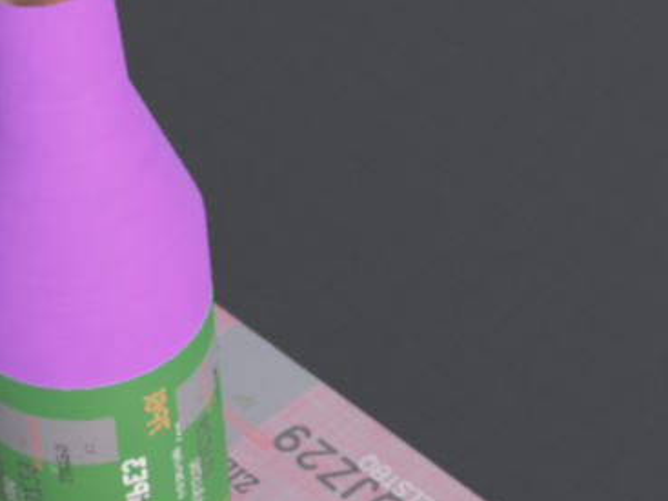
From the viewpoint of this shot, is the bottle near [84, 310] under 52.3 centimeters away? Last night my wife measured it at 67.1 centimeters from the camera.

Nope

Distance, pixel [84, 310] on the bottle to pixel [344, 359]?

119.2 centimeters

